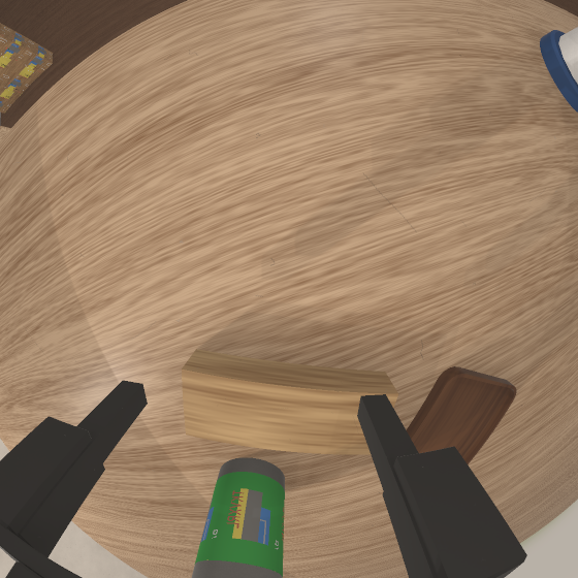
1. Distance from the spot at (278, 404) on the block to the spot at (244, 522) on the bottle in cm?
8
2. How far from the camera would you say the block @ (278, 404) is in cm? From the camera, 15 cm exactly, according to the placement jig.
15
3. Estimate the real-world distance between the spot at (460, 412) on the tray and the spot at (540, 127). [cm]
25
